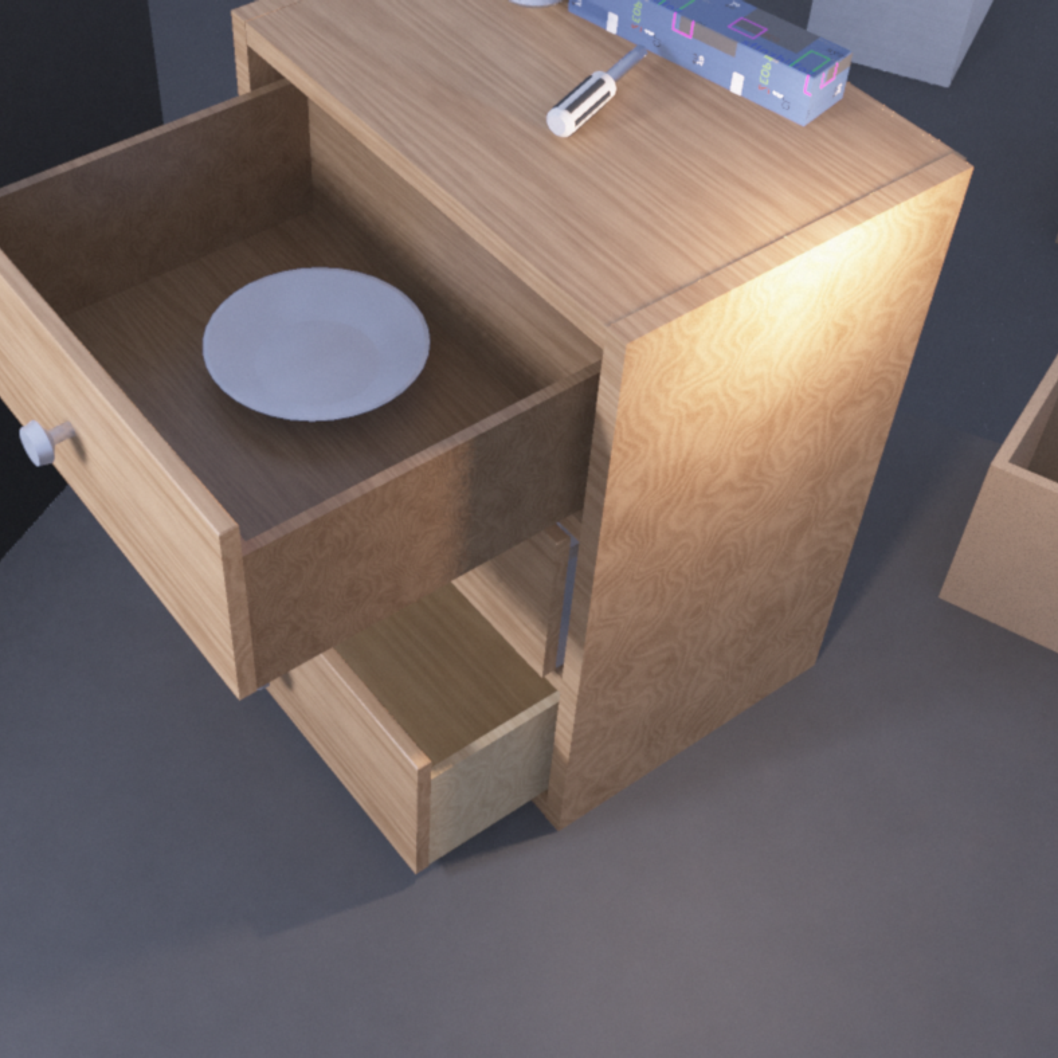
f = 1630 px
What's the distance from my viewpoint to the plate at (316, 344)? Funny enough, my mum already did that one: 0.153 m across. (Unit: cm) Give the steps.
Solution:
True size = 15.3 cm (given)
Edges: (203, 343), (428, 343)
Size in the image = 428 - 203 = 225 px
Depth = focal length * true size / size in the image = 1630 * 15.3 / 225 = 110.8 cm
